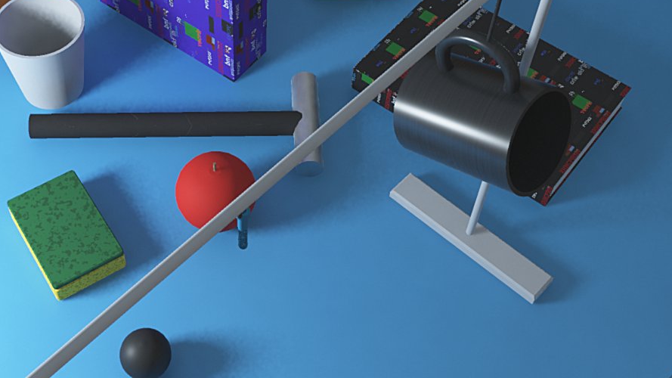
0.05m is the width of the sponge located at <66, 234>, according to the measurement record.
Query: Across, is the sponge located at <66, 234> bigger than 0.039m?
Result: yes
